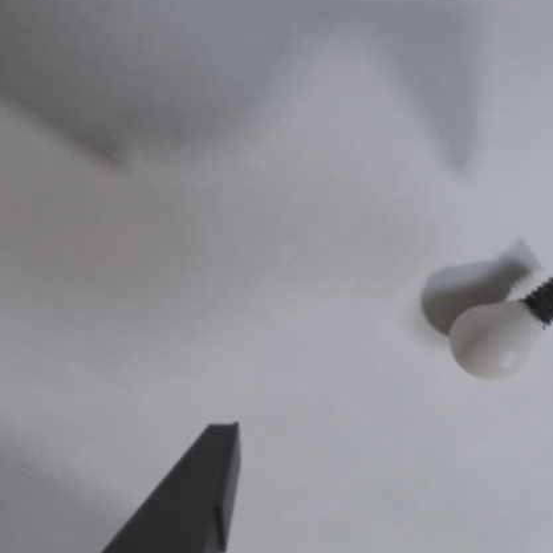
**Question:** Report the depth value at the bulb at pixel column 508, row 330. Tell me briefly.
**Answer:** 12.7cm, roughly.

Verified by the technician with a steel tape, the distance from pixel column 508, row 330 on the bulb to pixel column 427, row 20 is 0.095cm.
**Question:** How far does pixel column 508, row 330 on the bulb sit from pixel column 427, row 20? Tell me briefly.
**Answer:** It looks closer to 10cm, so I'd double-check that 0.095cm.

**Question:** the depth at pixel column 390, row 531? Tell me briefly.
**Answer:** I'd say 20.5cm.

